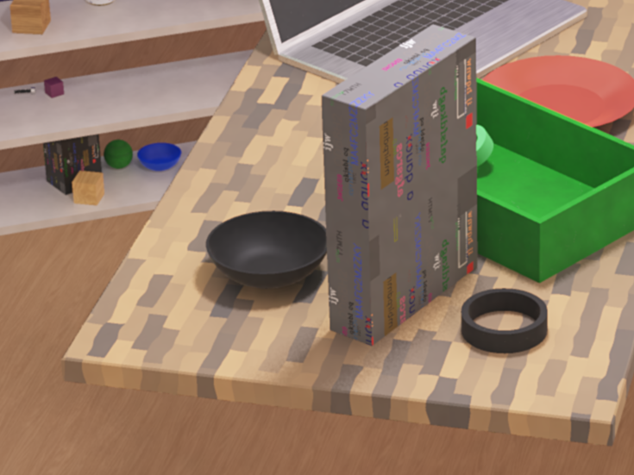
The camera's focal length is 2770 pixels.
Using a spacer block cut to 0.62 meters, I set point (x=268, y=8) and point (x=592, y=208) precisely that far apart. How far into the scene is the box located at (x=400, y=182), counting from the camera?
2.84 meters.
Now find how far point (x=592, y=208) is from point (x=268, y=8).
0.62 meters.
